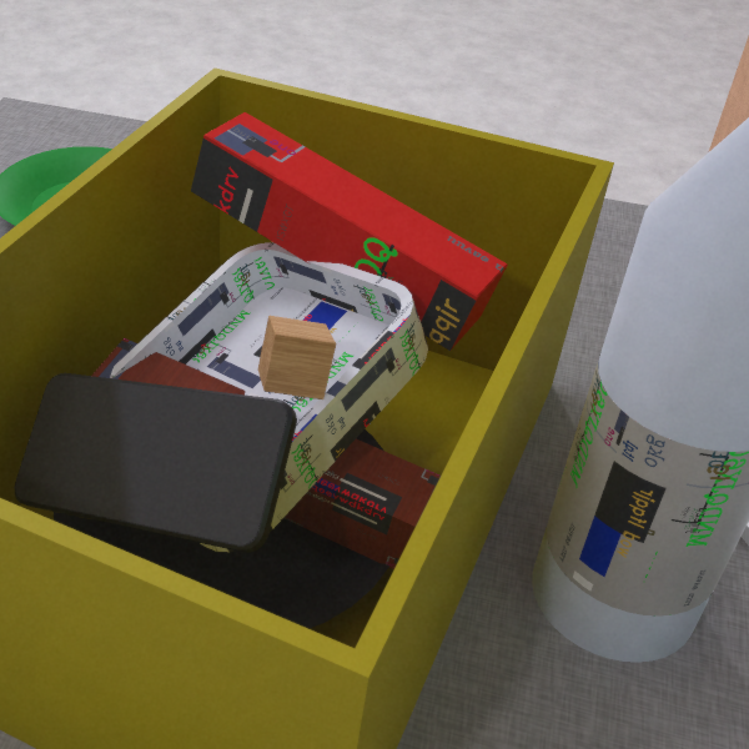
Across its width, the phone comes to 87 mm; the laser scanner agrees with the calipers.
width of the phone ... 87 mm
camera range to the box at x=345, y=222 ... 685 mm
